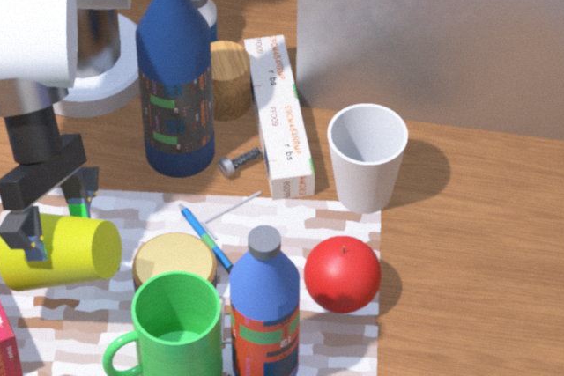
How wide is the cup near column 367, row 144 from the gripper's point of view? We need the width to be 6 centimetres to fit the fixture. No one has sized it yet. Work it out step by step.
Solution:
Distance ≈ 178.4 cm
Edge pixels: (331, 158), (401, 158)
Span in pixels = 401 − 331 = 70 px
Focal length ≈ 1760 px
Physical span = distance × span in pixels / focal length = 178.4 × 70 / 1760 = 7.1 cm
